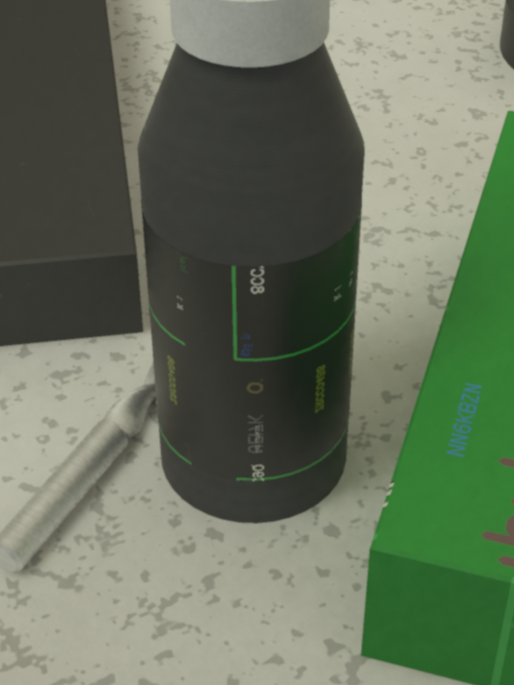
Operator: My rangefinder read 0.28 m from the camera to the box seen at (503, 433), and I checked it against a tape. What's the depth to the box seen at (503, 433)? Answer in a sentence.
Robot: The depth at the box seen at (503, 433) is 0.28 m.
